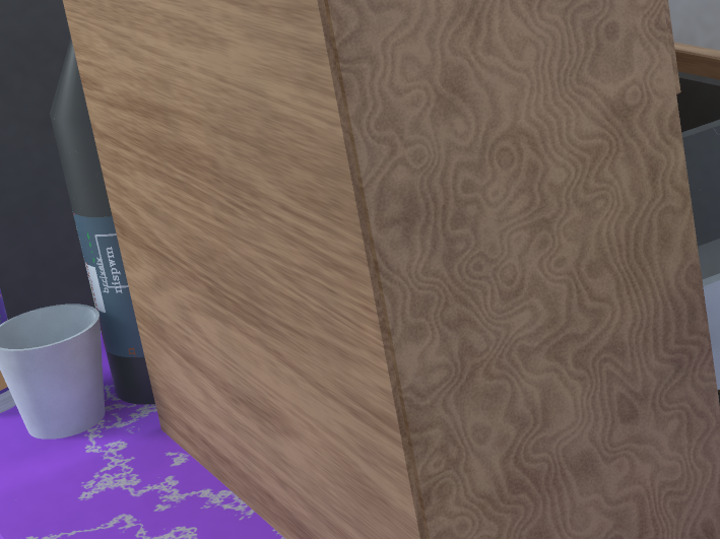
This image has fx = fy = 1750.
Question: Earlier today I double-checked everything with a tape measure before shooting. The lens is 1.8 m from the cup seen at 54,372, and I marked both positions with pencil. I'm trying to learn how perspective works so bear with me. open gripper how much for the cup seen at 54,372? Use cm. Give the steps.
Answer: Distance: about 180.0 cm (your figure)
Endpoints: (8, 387), (101, 356)
Apparent size = sqrt((101 - 8)^2 + (387 - 356)^2) = 98 px
True size = distance * apparent size / focal length = 180.0 * 98 / 1750 = 10.1 cm
